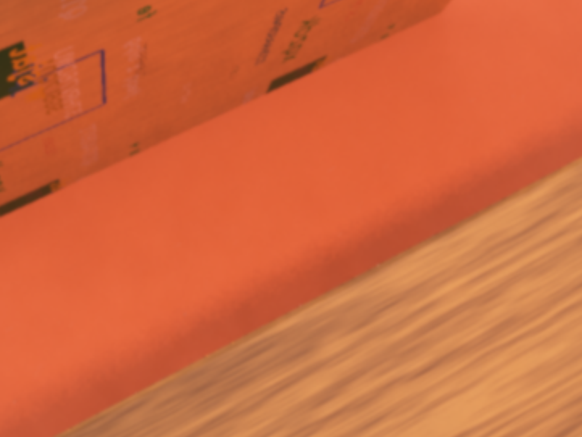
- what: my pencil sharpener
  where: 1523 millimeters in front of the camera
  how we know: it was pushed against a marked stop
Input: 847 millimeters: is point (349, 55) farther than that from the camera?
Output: Yep
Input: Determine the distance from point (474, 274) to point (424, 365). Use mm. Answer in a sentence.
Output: From point (474, 274) to point (424, 365) it is 39 millimeters.
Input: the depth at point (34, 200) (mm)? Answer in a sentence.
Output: The distance between the lens and point (34, 200) is 918 millimeters.
